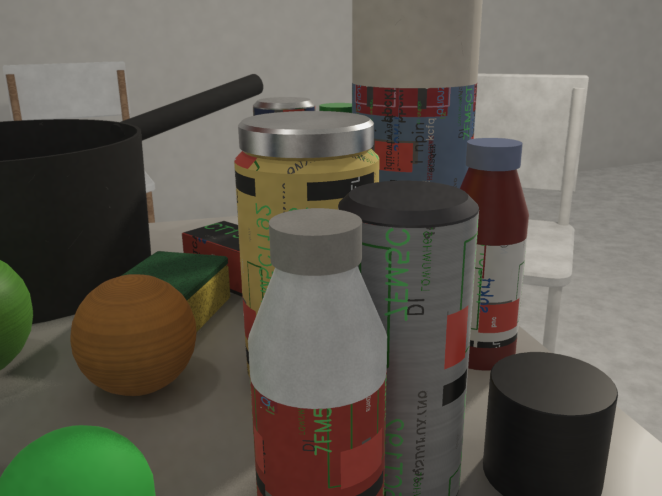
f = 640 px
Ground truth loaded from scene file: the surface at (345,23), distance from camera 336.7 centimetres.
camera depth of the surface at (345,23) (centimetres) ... 336.7
